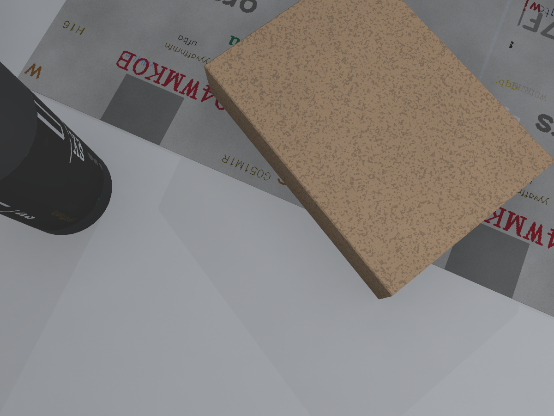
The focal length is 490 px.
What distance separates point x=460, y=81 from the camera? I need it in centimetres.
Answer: Approx. 26.8 centimetres.
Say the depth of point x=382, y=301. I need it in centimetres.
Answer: Approx. 27.2 centimetres.
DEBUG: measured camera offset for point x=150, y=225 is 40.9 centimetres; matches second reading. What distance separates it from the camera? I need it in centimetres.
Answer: 40.9 centimetres.
